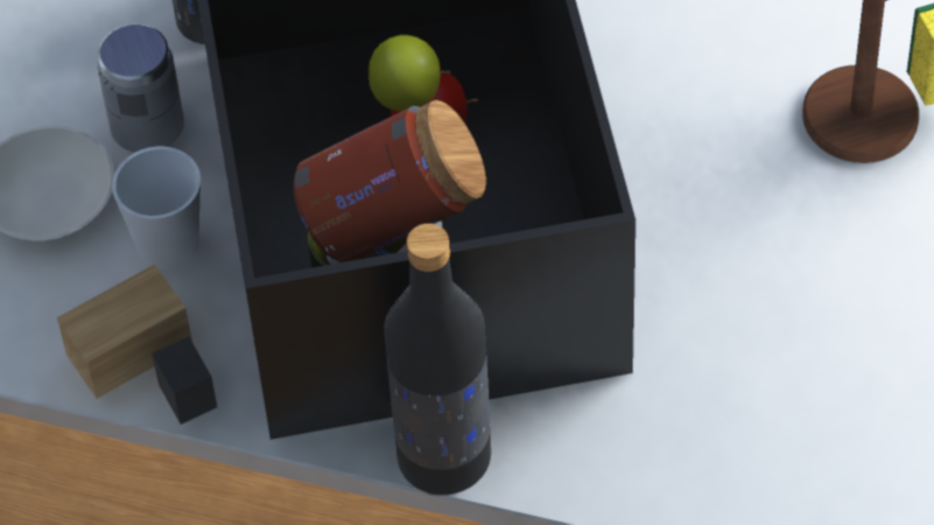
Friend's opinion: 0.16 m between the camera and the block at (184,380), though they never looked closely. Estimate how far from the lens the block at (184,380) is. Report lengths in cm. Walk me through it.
True size: about 6.2 cm
Edge pixels: (168, 346), (202, 414)
Apparent size = sqrt((202 - 168)^2 + (414 - 346)^2) = 76 px
Focal length: about 2920 px
Depth = focal length * true size / apparent size = 2920 * 6.2 / 76 = 238.2 cm
